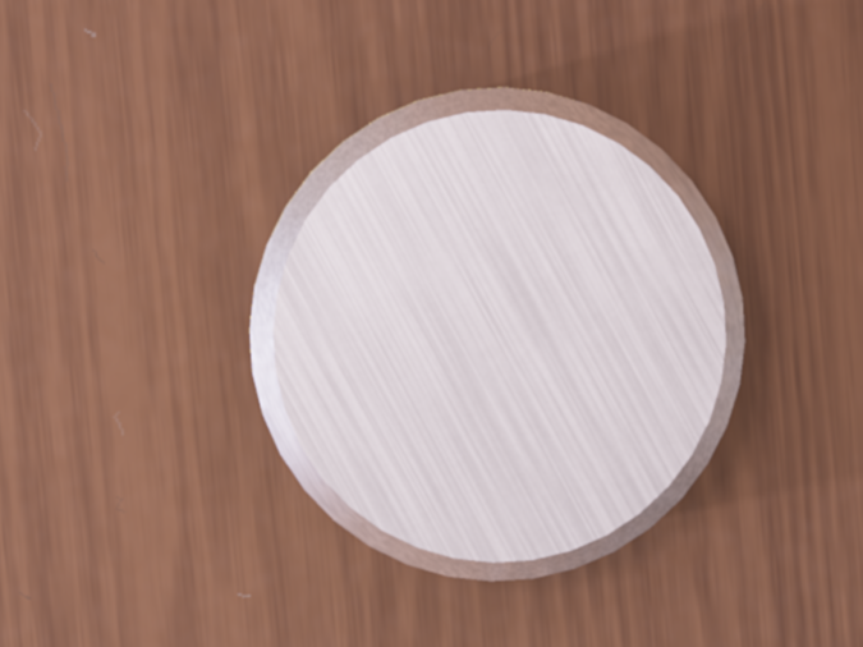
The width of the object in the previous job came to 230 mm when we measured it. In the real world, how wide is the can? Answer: 84 mm.
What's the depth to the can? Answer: 331 mm.
